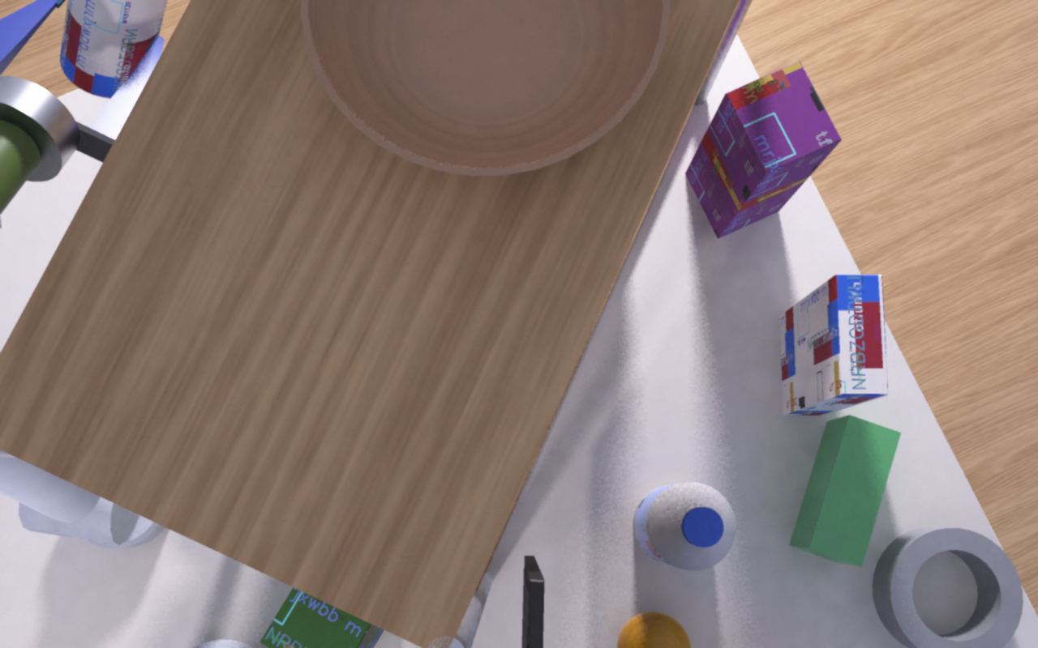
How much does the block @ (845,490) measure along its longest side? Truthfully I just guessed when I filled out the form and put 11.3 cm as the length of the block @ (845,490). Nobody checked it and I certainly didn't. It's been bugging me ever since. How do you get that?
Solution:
Distance ≈ 91.8 cm
Edge pixels: (825, 557), (866, 420)
Size in the image = √((866 − 825)² + (557 − 420)²) = 143 px
Focal length ≈ 1080 px
Actual size = distance × size in the image ÷ focal length = 91.8 × 143 ÷ 1080 = 12.2 cm
